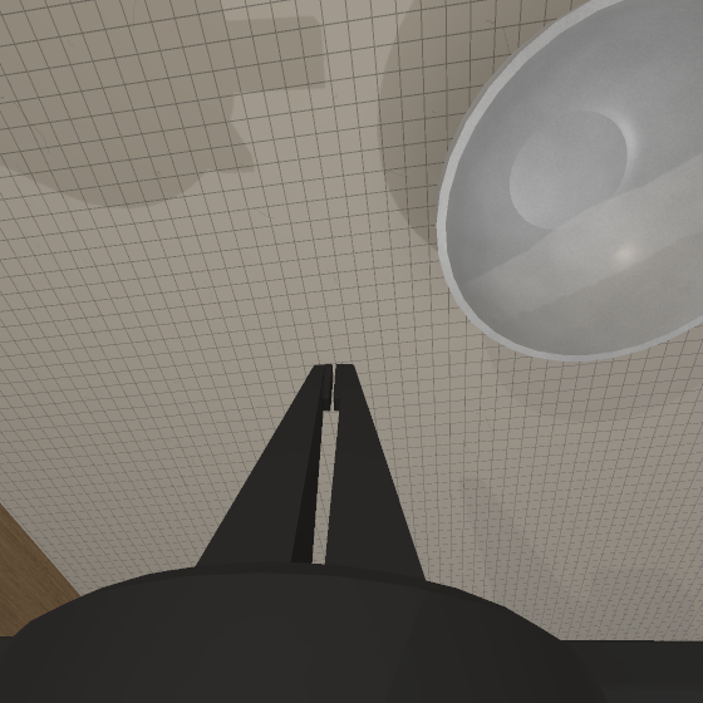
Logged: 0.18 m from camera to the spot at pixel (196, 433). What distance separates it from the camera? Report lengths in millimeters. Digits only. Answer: 180
